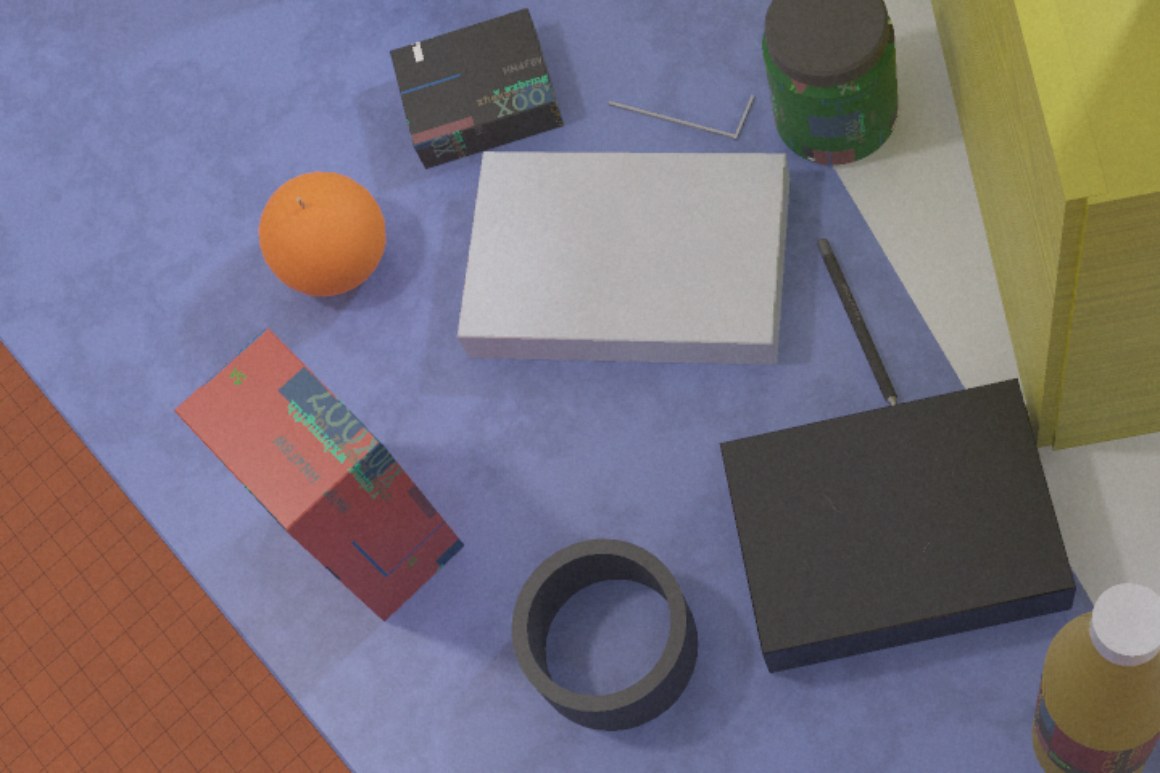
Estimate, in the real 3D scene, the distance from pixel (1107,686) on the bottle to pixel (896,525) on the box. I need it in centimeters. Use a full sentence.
As the crow flies, pixel (1107,686) on the bottle to pixel (896,525) on the box is 20.1 centimeters.
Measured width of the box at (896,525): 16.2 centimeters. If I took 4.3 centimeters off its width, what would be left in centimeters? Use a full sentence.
Going by the figure you gave, it's 11.9 centimeters.
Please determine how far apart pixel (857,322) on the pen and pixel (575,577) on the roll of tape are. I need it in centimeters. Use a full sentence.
The direct distance between pixel (857,322) on the pen and pixel (575,577) on the roll of tape works out to 21.7 centimeters.
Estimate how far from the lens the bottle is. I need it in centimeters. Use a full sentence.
The depth of the bottle is 77.6 centimeters.
